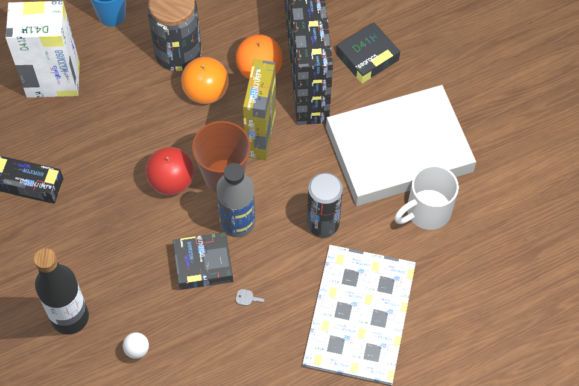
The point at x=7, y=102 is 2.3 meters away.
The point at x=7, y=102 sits 2.3 meters from the camera.
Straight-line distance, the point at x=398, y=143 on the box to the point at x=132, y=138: 0.5 meters.
